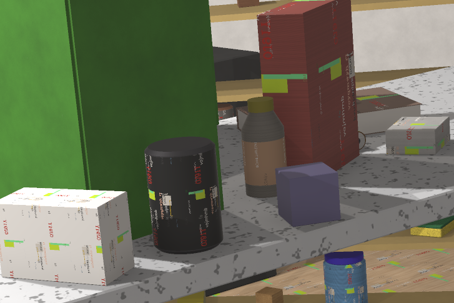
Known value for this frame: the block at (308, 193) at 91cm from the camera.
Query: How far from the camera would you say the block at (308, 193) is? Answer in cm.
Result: 91 cm
